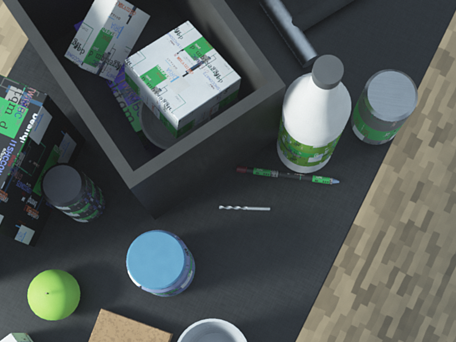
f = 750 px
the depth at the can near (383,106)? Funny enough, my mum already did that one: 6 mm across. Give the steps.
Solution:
6 mm can't be right, so I'll go by the picture.
Real size: about 6.3 cm
Endpoints: (361, 92), (405, 121)
Size in the image = sqrt((405 - 361)^2 + (121 - 92)^2) = 53 px
Distance from the camera = focal length * real size / size in the image = 750 * 6.3 / 53 = 89.2 cm
